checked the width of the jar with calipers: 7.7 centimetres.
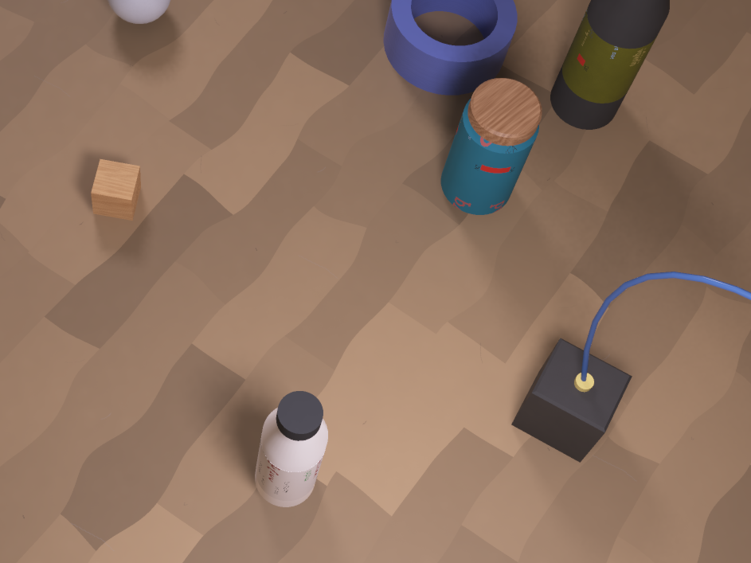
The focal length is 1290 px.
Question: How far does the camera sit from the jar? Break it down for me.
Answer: Physical size ≈ 7.7 cm (from the question)
Edge pixels: (456, 132), (525, 160)
Size in pixels = √((525 - 456)² + (160 - 132)²) = 74 px
Distance = focal length · physical size / size in pixels = 1290 · 7.7 / 74 = 134.2 cm
